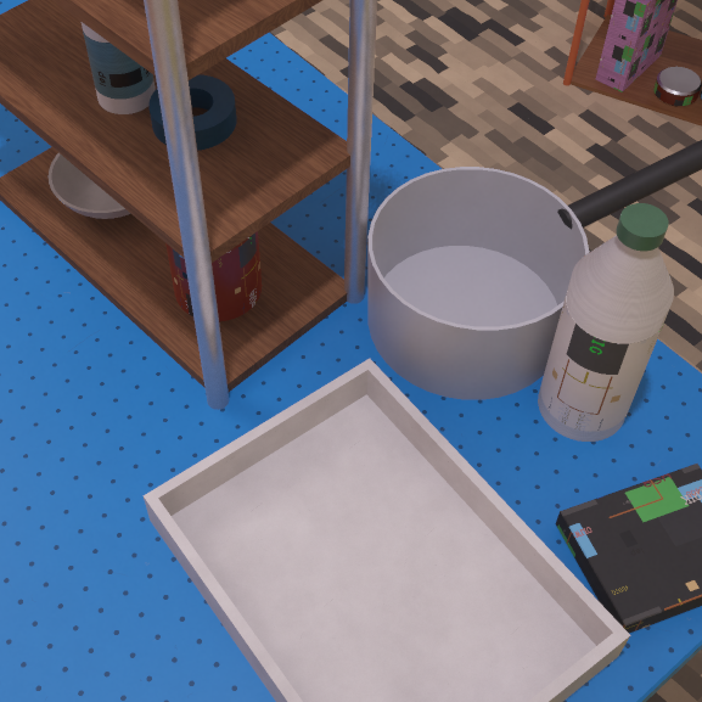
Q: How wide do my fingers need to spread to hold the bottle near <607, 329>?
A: 2.6 inches
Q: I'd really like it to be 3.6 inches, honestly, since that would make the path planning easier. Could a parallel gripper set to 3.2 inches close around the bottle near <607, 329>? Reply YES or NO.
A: YES
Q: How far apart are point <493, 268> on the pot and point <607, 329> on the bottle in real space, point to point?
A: 8.8 inches
